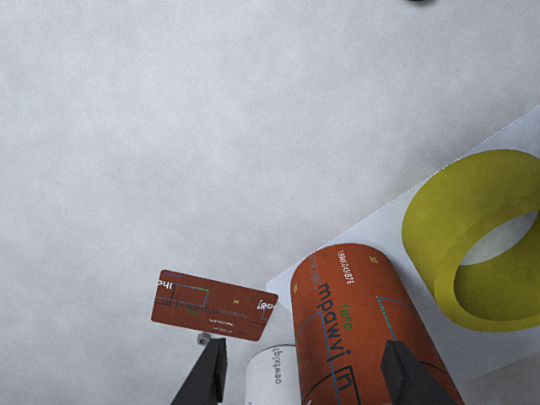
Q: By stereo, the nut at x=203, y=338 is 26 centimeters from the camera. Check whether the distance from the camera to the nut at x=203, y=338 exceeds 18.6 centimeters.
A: Yes
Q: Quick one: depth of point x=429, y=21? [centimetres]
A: 15.7 centimeters
